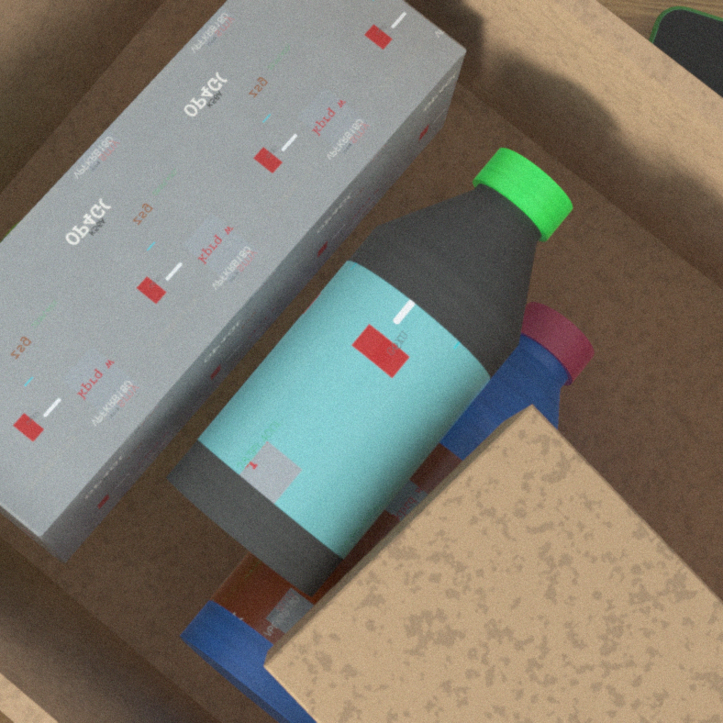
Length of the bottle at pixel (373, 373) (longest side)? Approx. 5.7 in
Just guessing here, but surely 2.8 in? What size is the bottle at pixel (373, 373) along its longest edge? Approx. 5.7 in
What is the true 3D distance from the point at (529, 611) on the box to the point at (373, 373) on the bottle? Approx. 3.3 in
